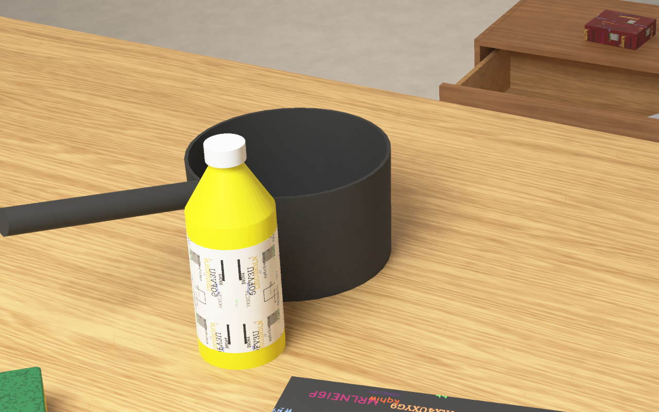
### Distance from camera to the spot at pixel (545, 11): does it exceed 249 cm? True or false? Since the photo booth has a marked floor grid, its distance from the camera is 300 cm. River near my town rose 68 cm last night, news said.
True

